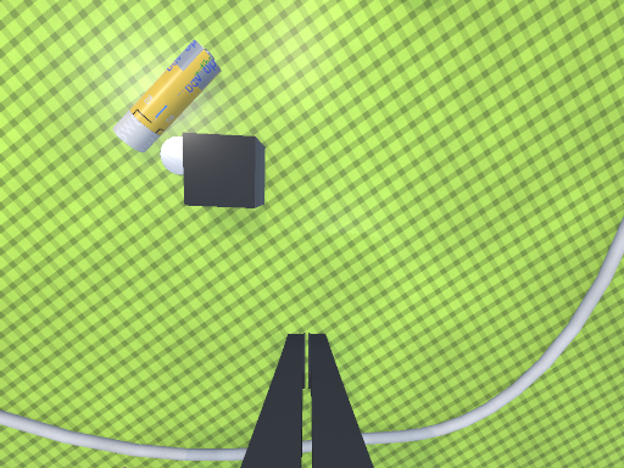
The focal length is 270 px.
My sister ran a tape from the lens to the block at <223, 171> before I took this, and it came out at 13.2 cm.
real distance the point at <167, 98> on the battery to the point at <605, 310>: 31.2 cm.
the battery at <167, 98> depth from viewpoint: 14.2 cm.
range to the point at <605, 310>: 18.9 cm.
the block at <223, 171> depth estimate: 13.2 cm.
